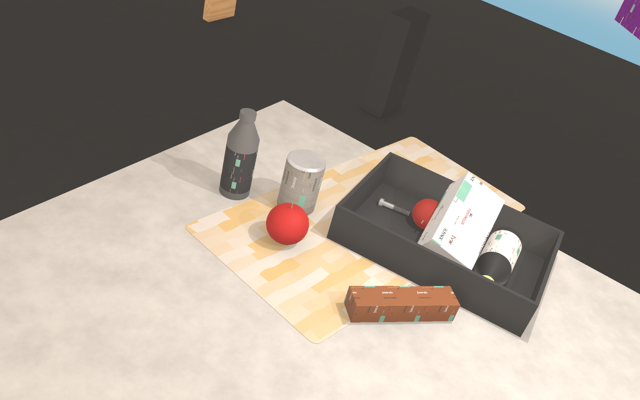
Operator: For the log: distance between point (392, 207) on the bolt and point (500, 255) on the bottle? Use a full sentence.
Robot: Going straight from point (392, 207) on the bolt to point (500, 255) on the bottle covers 24 cm.
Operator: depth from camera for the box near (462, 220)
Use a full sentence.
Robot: The camera sees the box near (462, 220) at a depth of 116 cm.
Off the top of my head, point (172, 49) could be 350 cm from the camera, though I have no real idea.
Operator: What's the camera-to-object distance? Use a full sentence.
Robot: The range from the camera to point (172, 49) is 341 cm.
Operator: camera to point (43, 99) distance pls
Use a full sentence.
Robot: The depth at point (43, 99) is 275 cm.
